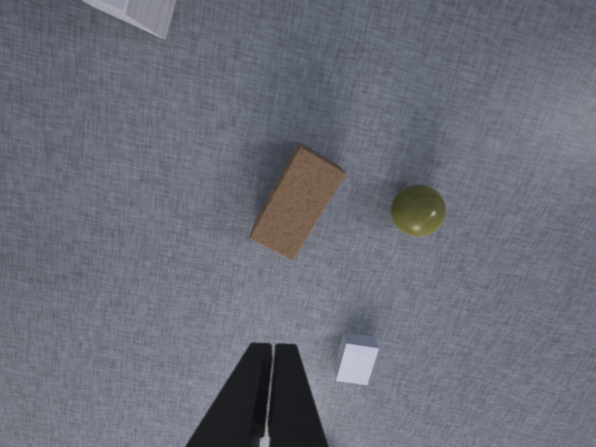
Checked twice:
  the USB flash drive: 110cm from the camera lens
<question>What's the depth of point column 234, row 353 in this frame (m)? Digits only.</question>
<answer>0.305</answer>
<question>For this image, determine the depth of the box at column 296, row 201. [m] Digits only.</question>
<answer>0.218</answer>
